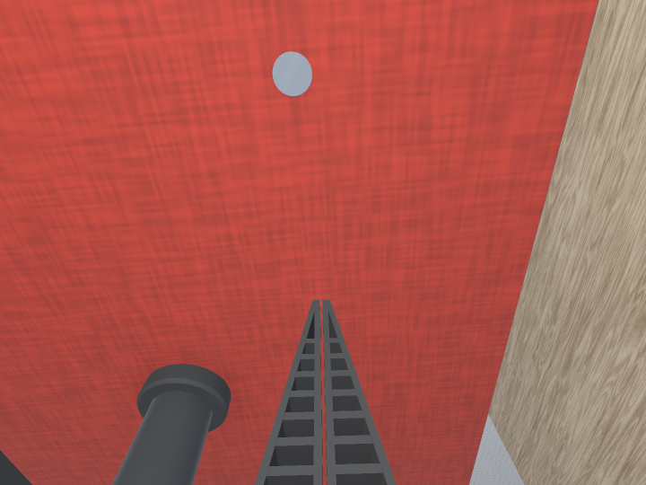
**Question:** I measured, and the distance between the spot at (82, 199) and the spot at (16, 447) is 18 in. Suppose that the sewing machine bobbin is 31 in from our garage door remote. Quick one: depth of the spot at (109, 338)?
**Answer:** About 15.6 in.

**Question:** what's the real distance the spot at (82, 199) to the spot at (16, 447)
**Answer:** 18 in.

